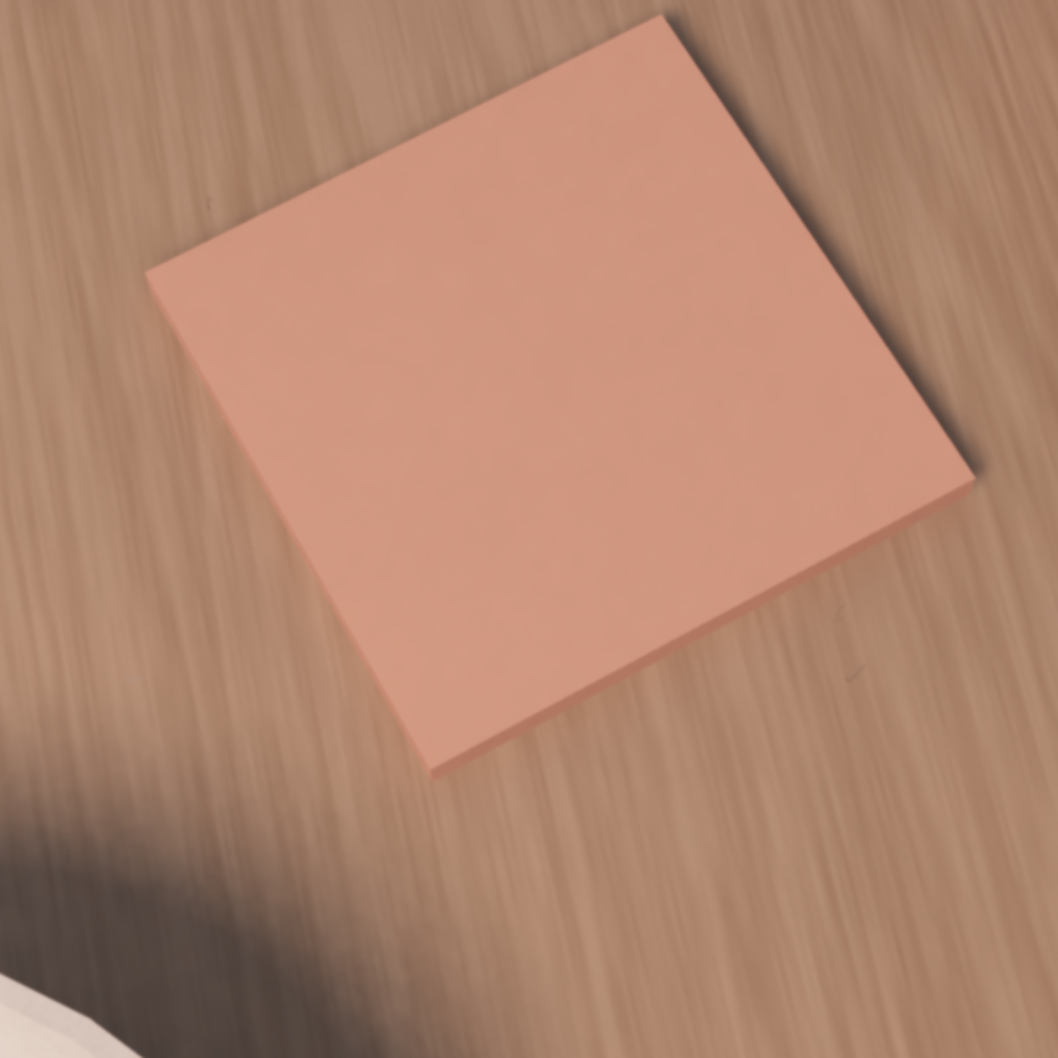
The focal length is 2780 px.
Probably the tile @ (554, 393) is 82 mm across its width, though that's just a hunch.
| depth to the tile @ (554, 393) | 382 mm |
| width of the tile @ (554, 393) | 84 mm |
